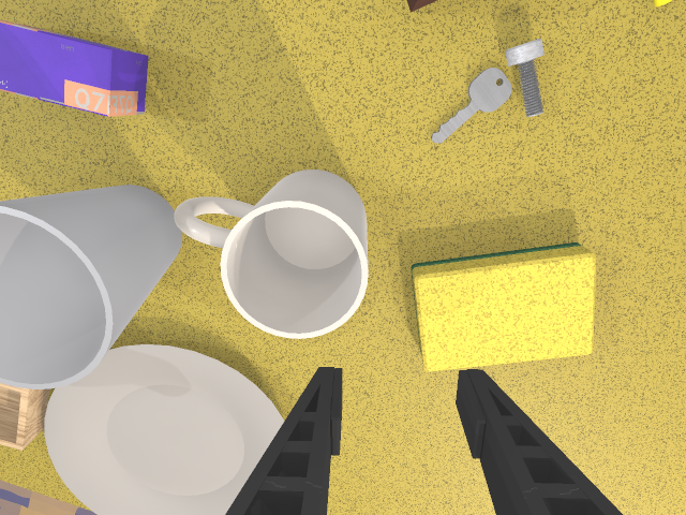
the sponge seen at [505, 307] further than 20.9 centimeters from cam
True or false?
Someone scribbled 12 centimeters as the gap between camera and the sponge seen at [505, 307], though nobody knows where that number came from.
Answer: True.
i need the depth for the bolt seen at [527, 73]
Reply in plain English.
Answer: The bolt seen at [527, 73] sits 24.6 centimeters from the camera.
